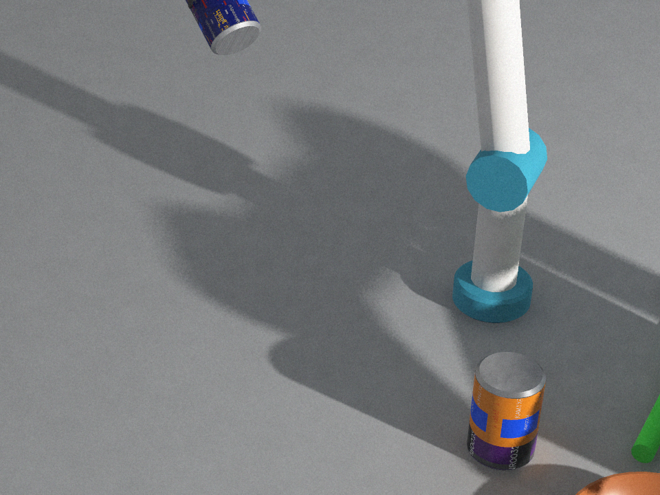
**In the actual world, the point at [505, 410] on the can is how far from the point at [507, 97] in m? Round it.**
0.4 m

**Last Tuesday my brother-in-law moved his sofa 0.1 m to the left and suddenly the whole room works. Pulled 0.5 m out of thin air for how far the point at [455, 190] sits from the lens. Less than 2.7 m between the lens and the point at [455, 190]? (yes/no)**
yes

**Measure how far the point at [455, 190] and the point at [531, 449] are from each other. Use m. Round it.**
0.6 m

